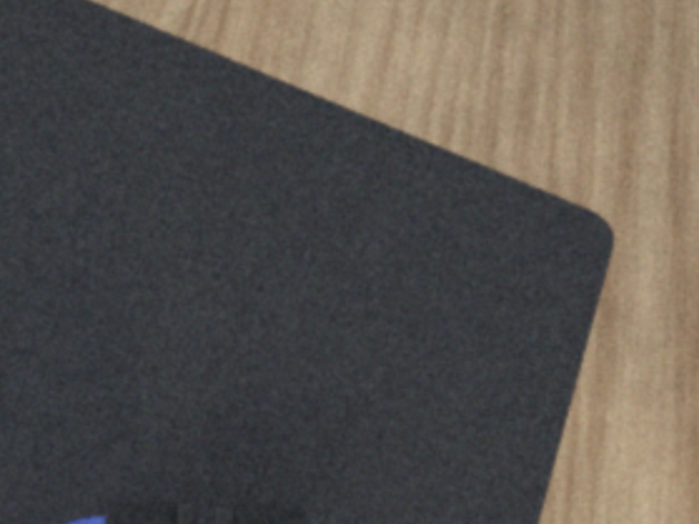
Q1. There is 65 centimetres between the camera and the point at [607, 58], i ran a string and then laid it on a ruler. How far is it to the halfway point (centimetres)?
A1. 32.5 centimetres

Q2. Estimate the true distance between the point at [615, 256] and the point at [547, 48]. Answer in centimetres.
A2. ~13.9 centimetres

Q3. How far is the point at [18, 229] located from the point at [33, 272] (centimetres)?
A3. ~2.5 centimetres

